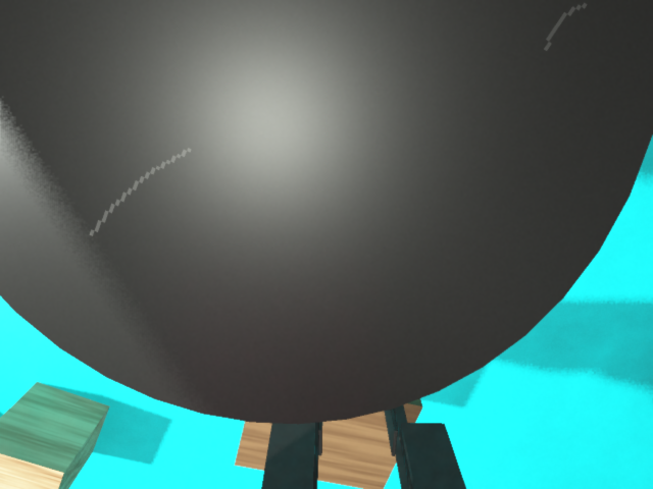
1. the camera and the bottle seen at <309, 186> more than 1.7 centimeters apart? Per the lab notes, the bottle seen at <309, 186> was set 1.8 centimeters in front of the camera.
yes
